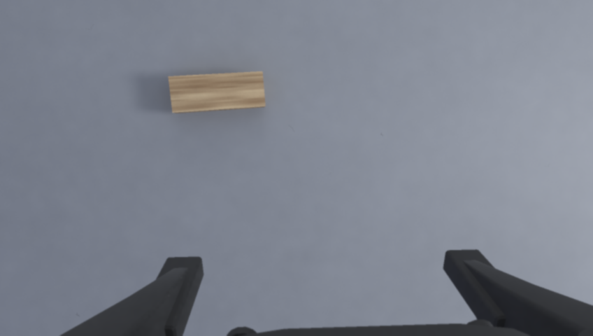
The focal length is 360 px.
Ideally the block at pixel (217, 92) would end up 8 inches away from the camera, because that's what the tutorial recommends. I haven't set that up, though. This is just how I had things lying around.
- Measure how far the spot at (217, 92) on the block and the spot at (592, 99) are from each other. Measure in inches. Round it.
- 9 inches
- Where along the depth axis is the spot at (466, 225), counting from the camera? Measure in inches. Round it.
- 9 inches
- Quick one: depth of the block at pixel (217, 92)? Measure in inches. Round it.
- 7 inches
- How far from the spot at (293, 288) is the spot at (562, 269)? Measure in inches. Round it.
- 7 inches
